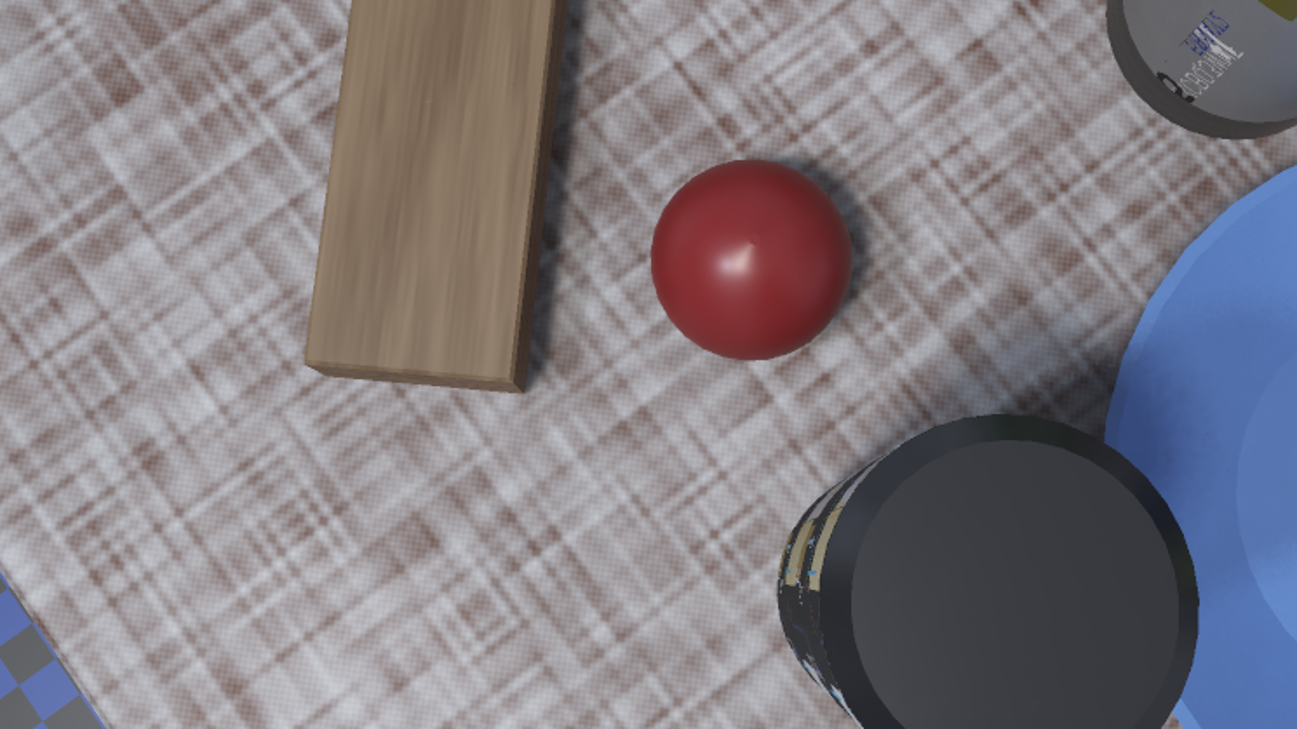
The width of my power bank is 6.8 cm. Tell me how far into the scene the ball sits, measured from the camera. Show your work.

Physical span: about 4.1 cm
Edges: (679, 189), (820, 330)
Span in the image = sqrt((820 - 679)^2 + (330 - 189)^2) = 199 px
Focal length: about 1600 px
Depth = focal length * physical span / span in the image = 1600 * 4.1 / 199 = 33.0 cm
